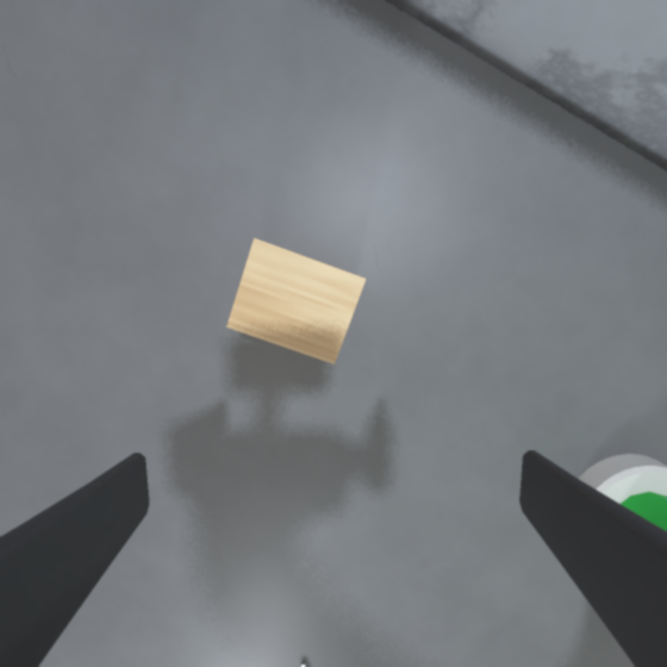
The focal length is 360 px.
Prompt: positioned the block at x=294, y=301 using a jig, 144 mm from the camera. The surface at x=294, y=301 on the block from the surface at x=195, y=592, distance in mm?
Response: 214

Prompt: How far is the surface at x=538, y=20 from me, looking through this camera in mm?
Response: 153

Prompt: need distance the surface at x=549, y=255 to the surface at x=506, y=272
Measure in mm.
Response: 24

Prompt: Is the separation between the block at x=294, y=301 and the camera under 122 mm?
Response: no

